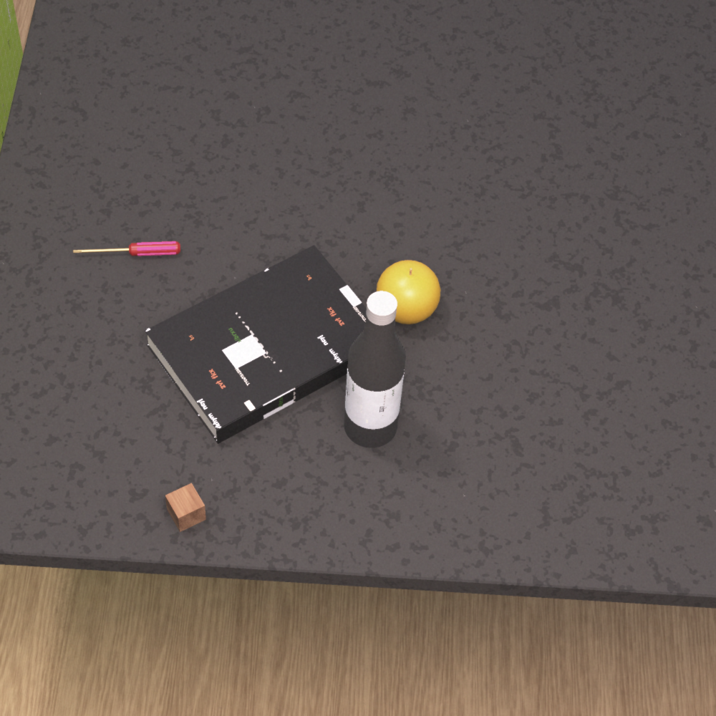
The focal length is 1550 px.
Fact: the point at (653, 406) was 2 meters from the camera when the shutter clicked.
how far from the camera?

2 meters

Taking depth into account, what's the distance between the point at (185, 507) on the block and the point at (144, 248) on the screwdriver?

Roughly 0.41 meters

